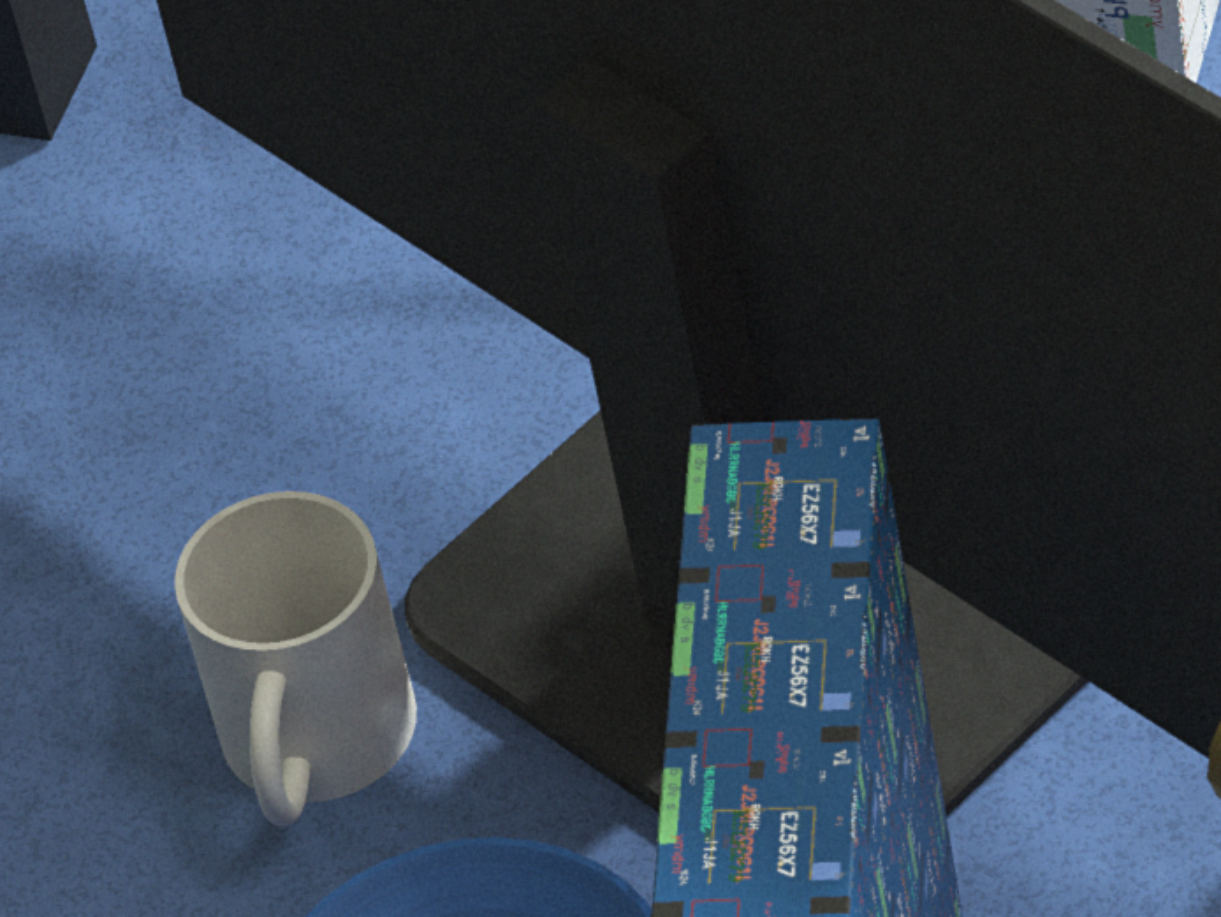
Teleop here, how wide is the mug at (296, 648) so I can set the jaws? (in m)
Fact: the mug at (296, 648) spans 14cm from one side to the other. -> 0.14
